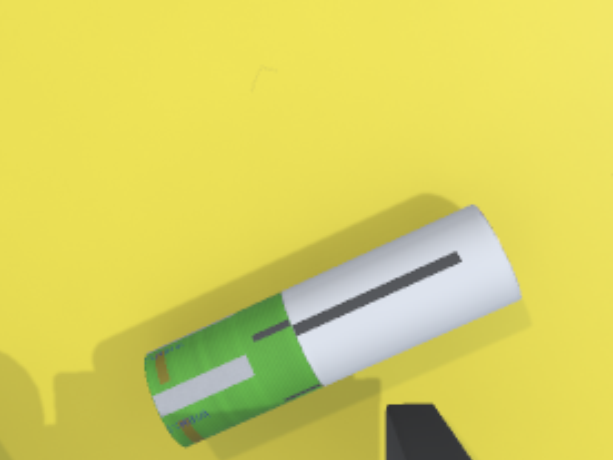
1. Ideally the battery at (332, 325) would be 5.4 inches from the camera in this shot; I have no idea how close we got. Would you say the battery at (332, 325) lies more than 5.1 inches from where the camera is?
yes
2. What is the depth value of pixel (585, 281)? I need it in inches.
7.1
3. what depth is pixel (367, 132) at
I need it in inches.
6.7
